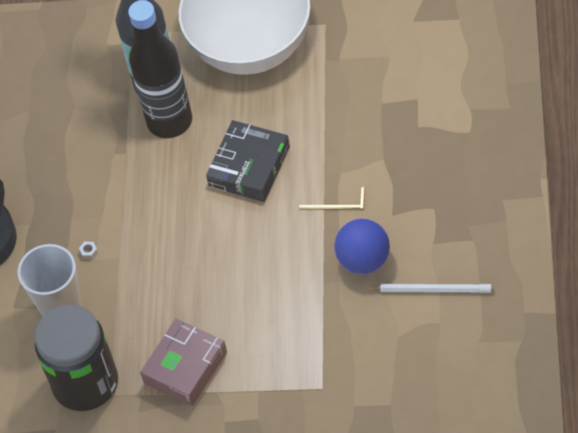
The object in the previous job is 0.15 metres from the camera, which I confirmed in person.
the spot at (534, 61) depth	2.89 metres.
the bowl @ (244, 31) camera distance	2.96 metres.
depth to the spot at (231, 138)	2.84 metres.
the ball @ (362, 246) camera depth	2.7 metres.
